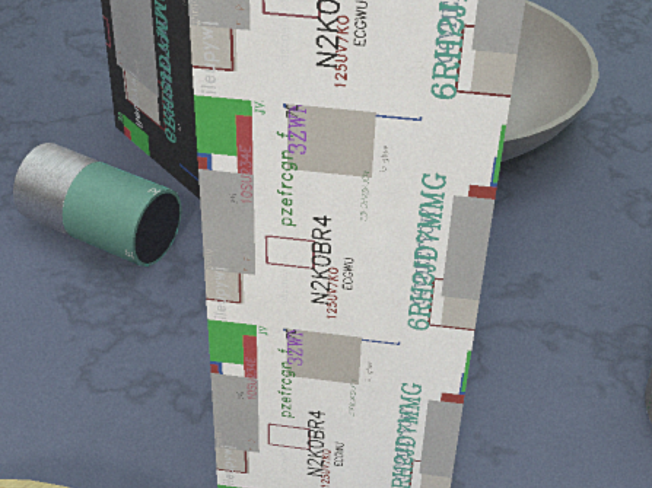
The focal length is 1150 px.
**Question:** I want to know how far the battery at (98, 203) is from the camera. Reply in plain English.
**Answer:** The battery at (98, 203) has a depth from the camera of 44.9cm.

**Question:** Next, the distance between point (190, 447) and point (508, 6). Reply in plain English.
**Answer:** The segment joining point (190, 447) and point (508, 6) has a length of 20.9cm.

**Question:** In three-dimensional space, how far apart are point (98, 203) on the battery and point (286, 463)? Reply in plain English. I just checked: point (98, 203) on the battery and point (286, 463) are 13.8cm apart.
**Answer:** Straight-line distance, point (98, 203) on the battery to point (286, 463): 13.8cm.

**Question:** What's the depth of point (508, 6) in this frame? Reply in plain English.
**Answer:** Along the camera's viewing axis, point (508, 6) is 22.1cm out.

